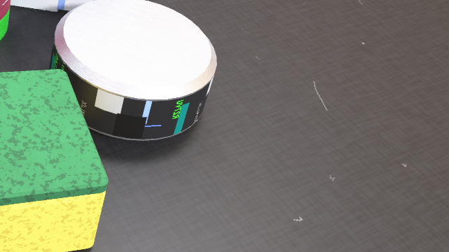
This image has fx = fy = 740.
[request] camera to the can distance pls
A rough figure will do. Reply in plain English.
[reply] Its depth is about 14 inches.
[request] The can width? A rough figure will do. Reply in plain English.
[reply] It's about 3 inches across.
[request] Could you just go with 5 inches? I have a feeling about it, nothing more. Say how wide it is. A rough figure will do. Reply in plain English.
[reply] 3 inches, roughly.
